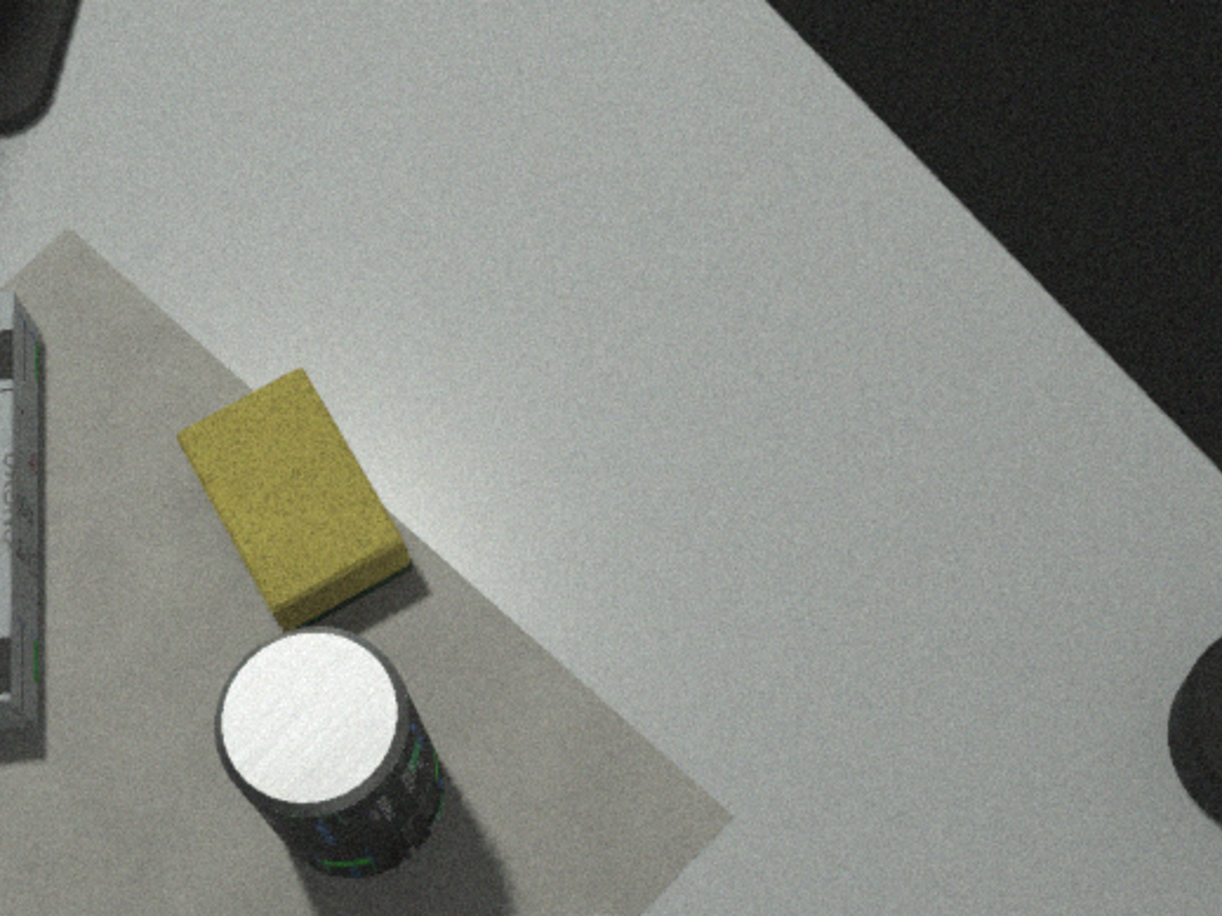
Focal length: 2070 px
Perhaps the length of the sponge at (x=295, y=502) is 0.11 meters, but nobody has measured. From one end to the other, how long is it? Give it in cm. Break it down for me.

Depth ~ 90.0 cm
Edge pixels: (240, 400), (352, 602)
Size in pixels = sqrt((352 - 240)**2 + (602 - 400)**2) = 231 px
Physical size = depth * size in pixels / focal length = 90.0 * 231 / 2070 = 10.0 cm
